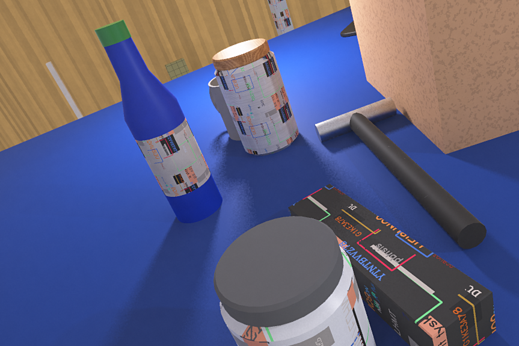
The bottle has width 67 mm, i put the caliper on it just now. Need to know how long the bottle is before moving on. approximately 267 mm
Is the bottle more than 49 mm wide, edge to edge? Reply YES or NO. YES
